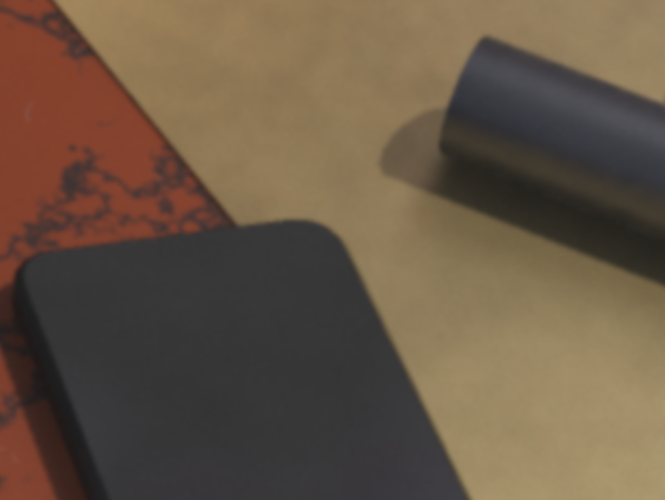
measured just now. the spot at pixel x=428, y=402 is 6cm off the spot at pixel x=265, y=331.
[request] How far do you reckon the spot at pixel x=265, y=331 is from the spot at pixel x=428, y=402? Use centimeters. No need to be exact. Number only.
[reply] 6
